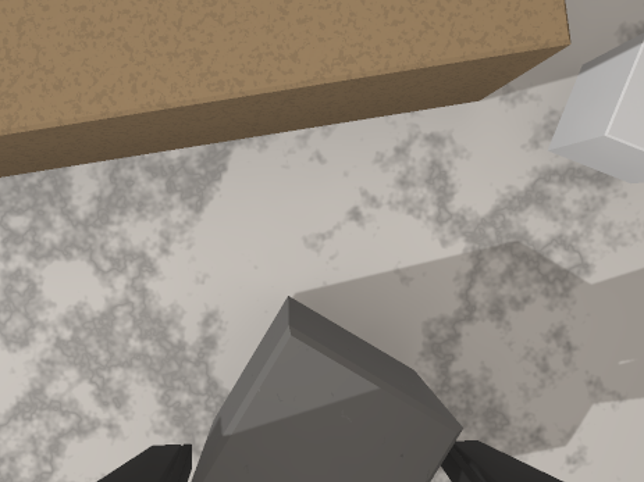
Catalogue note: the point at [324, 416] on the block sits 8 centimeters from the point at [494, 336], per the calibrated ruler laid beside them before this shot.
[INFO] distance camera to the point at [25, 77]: 11 centimeters
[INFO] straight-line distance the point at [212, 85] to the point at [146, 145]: 5 centimeters
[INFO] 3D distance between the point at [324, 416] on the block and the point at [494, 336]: 8 centimeters
